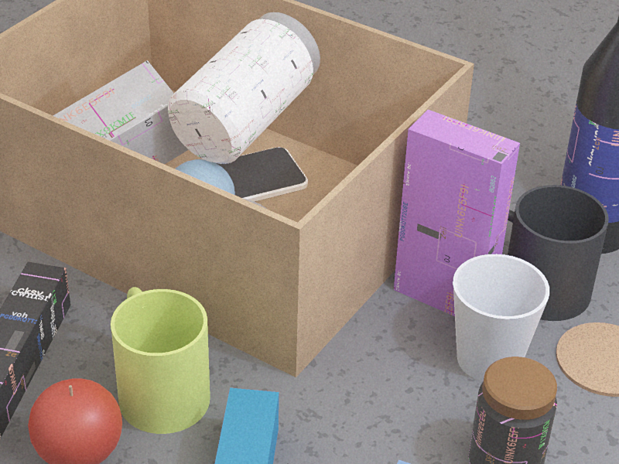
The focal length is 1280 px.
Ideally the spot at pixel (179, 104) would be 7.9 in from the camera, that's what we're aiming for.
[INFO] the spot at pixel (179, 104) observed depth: 45.9 in
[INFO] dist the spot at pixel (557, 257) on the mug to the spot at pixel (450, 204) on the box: 4.4 in
